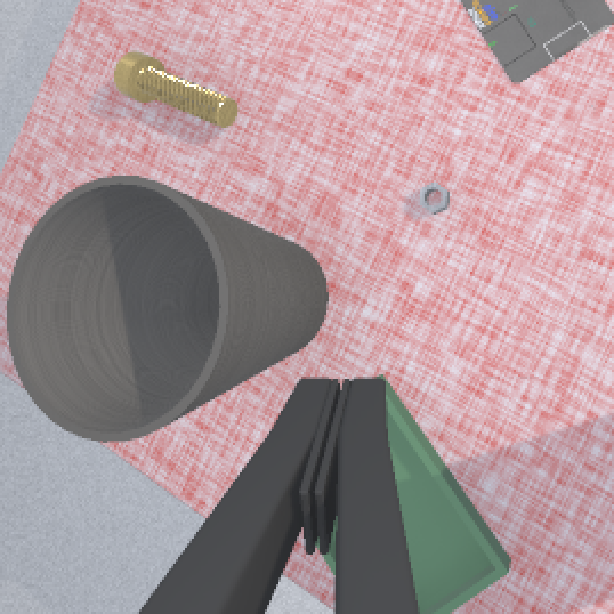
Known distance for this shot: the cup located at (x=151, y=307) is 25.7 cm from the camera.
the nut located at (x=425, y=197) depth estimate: 24.1 cm
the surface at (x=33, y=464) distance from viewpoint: 160 cm
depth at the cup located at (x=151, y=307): 25.7 cm
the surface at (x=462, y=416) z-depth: 24.3 cm
